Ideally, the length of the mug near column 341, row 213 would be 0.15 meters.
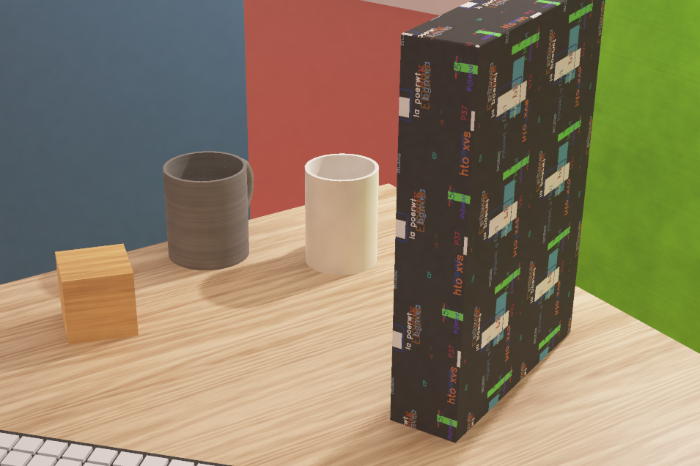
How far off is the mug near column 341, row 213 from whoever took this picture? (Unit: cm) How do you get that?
Actual size ≈ 11.2 cm
Edges: (341, 154), (341, 274)
Size in pixels = 274 − 154 = 120 px
Focal length ≈ 1280 px
Depth = focal length × actual size / size in pixels = 1280 × 11.2 / 120 = 119.5 cm
